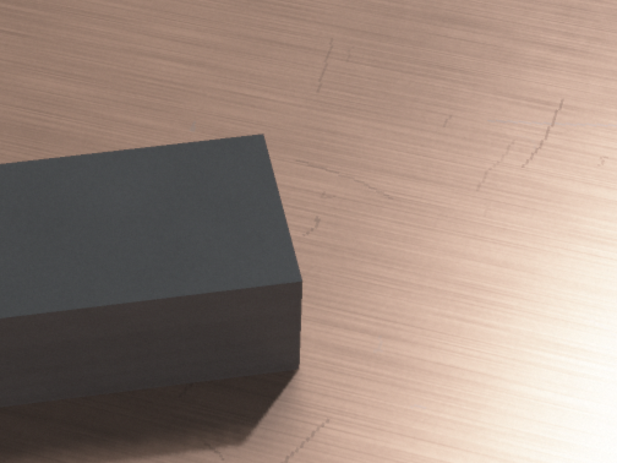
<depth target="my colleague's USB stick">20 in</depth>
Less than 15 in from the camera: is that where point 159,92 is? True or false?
True.

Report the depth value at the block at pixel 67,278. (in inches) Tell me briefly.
11 in.

